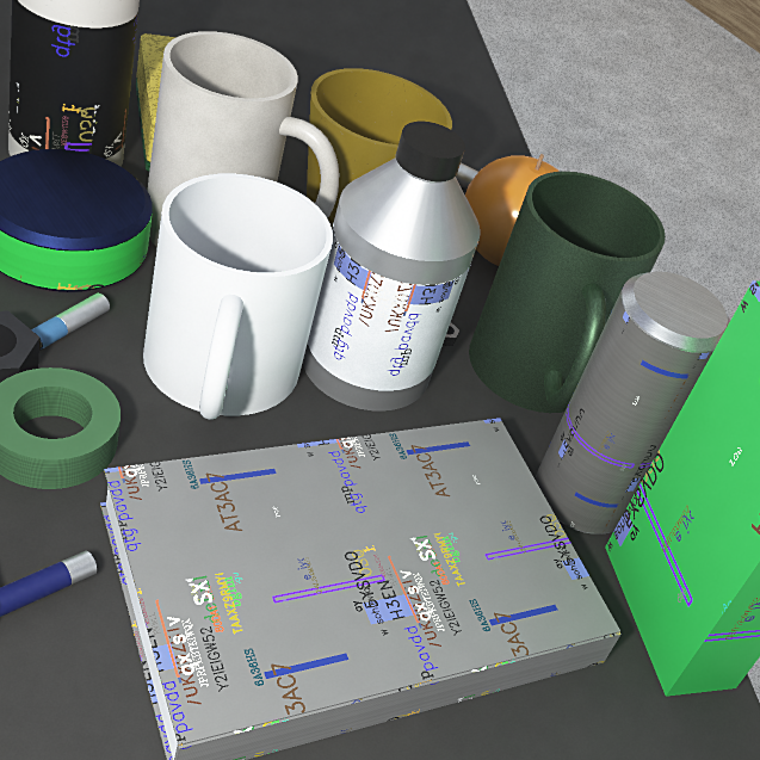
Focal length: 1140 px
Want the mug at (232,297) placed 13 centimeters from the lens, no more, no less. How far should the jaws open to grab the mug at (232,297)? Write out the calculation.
Depth ≈ 53.0 cm
Edges: (153, 278), (313, 318)
Span in the image = √((313 - 153)² + (318 - 278)²) = 165 px
True span = depth · span in the image / focal length = 53.0 · 165 / 1140 = 7.7 cm
